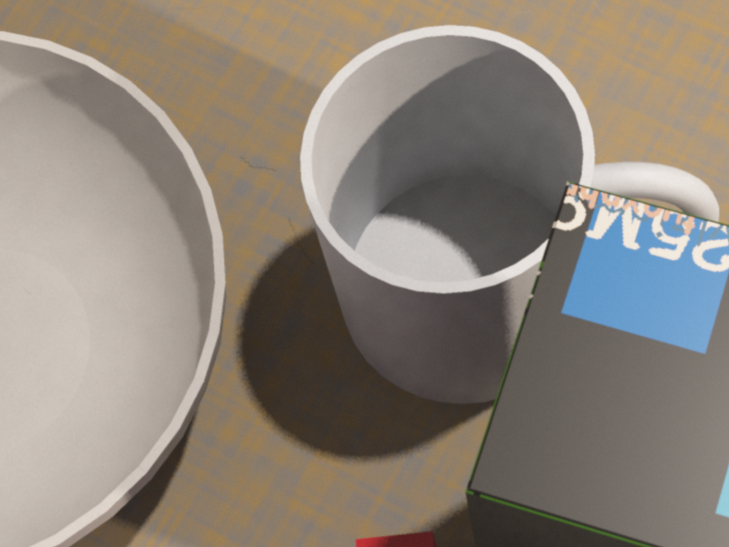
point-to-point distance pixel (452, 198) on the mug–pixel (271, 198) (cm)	6
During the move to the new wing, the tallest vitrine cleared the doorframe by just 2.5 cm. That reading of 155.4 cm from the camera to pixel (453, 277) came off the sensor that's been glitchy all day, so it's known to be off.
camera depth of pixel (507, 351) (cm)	51.9
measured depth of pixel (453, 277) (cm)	56.9
